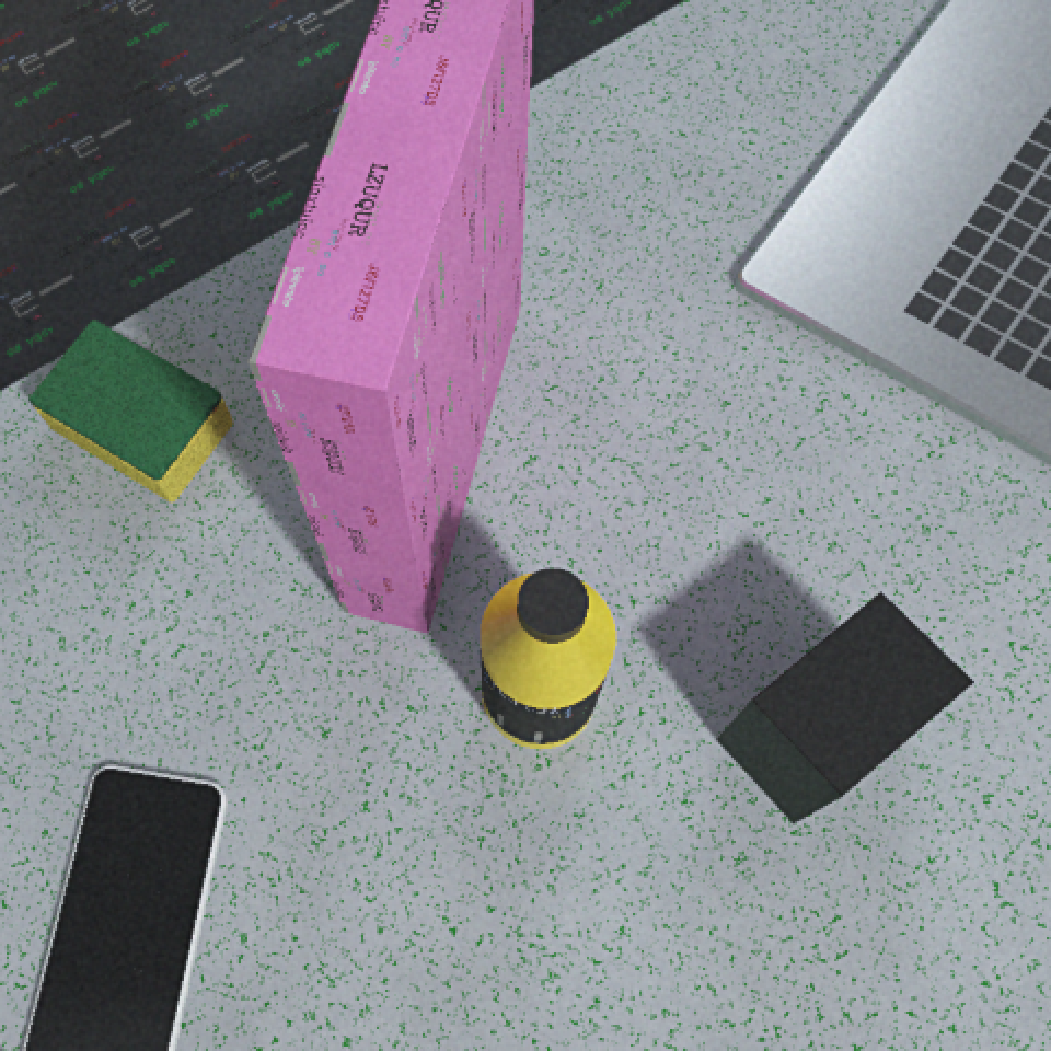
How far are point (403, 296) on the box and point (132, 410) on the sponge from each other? approximately 32.5 centimeters
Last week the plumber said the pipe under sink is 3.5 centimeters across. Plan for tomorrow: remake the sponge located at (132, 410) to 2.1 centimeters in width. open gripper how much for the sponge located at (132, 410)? approximately 7 centimeters
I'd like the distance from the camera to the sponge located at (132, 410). approximately 70.3 centimeters
